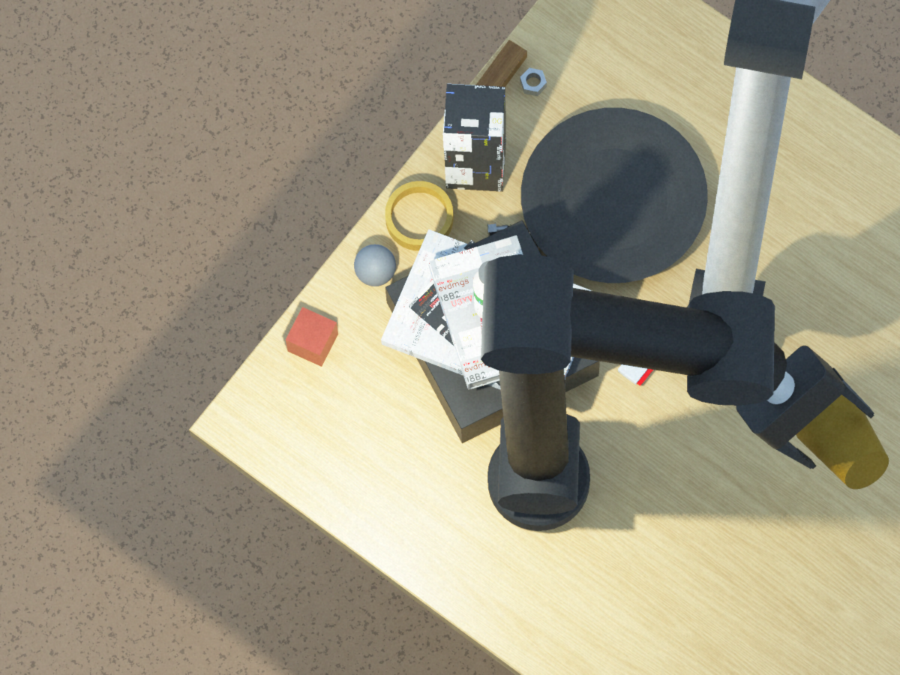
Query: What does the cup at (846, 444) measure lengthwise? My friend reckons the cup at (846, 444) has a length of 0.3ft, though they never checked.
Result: 0.4ft
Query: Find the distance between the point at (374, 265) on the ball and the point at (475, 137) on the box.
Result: 0.8ft
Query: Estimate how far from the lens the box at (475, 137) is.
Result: 16.9ft
